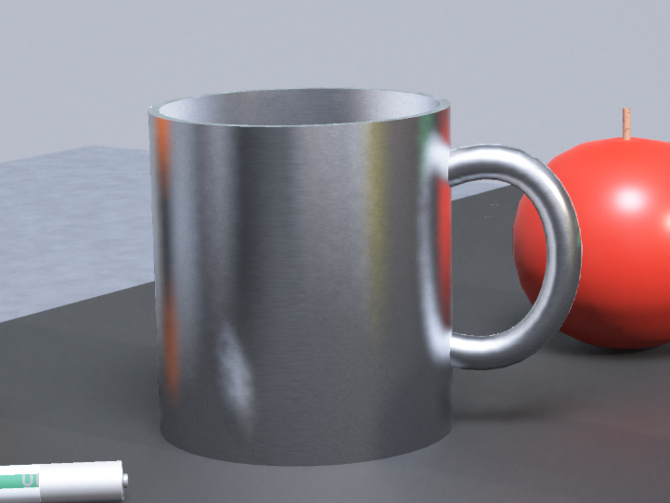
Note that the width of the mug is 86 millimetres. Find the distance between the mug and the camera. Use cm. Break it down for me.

Physical size = 8.6 cm, as given
Endpoints: (155, 282), (581, 266)
Apparent size = √((581 − 155)² + (282 − 266)²) = 426 px
Focal length ≈ 2190 px
Distance = focal length × physical size / apparent size = 2190 × 8.6 / 426 = 44.2 cm
